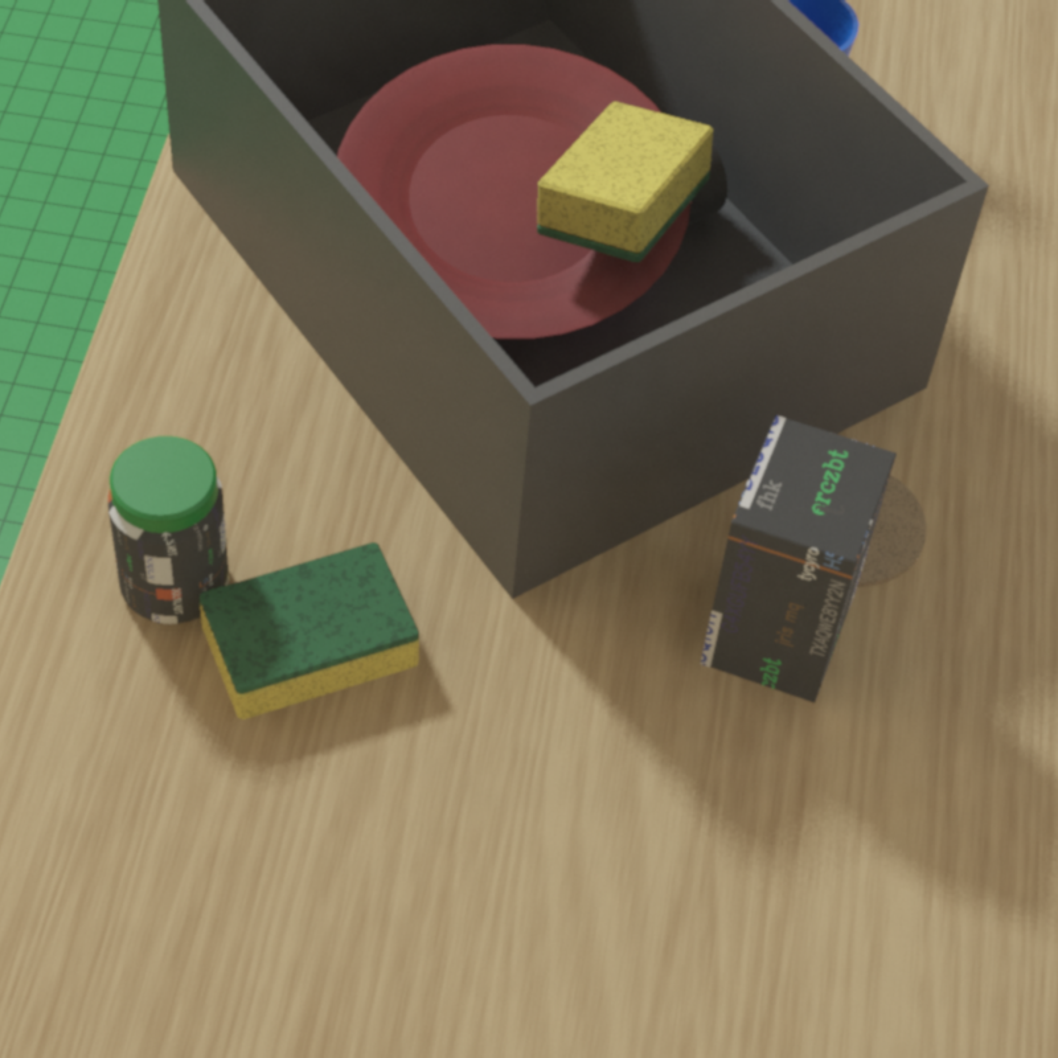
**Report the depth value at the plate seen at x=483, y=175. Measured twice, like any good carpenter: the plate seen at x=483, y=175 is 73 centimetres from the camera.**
That's 73 centimetres.

